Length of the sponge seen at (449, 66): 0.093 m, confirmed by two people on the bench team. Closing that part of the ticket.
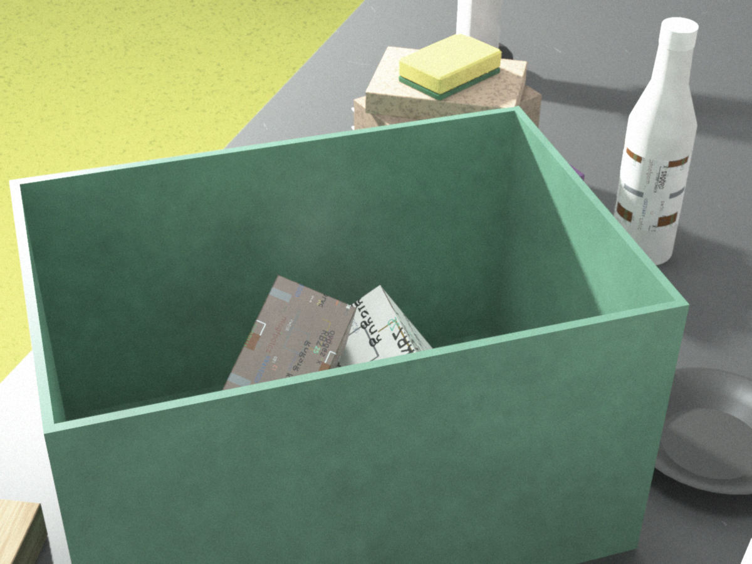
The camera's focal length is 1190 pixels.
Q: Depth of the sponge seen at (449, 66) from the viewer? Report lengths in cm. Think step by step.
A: Real size ≈ 9.3 cm (as stated)
Endpoints: (407, 84), (494, 47)
Apparent size = sqrt((494 - 407)^2 + (84 - 47)^2) = 95 px
Depth = focal length * real size / apparent size = 1190 * 9.3 / 95 = 116.5 cm
